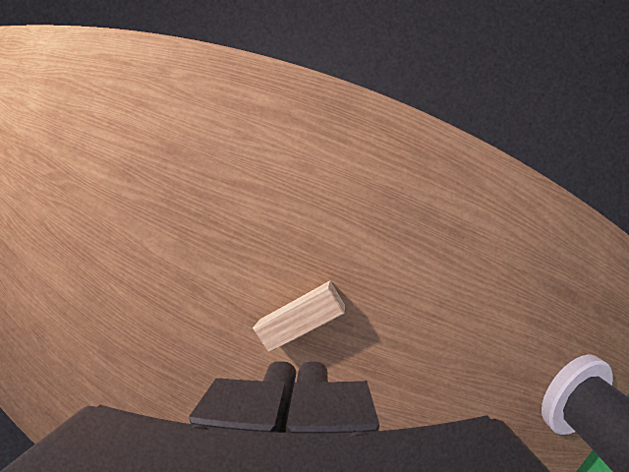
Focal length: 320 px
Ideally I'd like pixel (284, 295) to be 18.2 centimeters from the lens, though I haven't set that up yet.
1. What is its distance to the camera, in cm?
25.5 centimeters
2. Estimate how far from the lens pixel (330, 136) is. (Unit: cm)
24.2 centimeters
